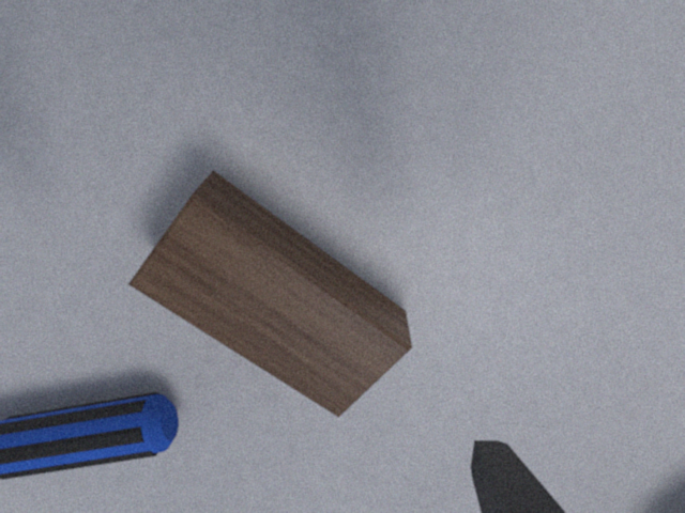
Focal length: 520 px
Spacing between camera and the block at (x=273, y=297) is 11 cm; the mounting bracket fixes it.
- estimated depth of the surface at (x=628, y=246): 12 cm
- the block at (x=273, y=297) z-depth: 11 cm
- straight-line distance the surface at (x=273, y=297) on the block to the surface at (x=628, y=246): 8 cm
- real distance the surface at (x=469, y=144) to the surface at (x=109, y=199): 8 cm
